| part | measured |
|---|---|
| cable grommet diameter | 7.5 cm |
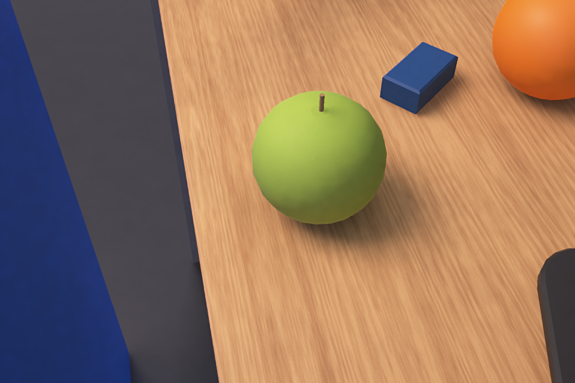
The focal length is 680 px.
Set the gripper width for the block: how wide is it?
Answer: 3.2 cm.
